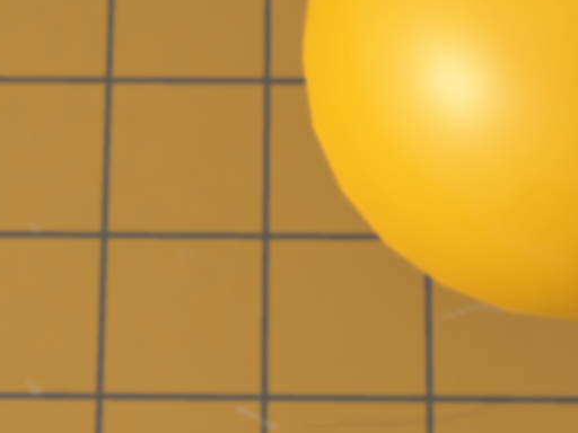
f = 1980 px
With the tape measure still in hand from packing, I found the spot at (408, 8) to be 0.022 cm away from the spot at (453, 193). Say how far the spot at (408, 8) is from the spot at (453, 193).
About 0.022 metres, going by the photo. Is 0.022 cm a typo?

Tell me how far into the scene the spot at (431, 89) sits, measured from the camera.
That's 0.228 metres.

